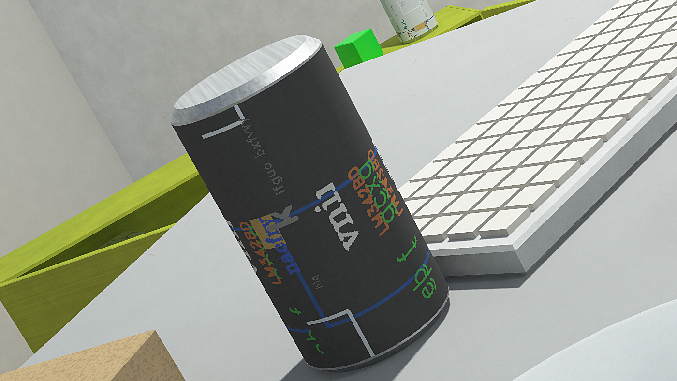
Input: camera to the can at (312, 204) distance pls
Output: ~0.492 meters
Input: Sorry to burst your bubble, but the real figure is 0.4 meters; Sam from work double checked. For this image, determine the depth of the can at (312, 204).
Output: 0.4 meters
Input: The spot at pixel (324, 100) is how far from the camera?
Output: ~0.4 meters
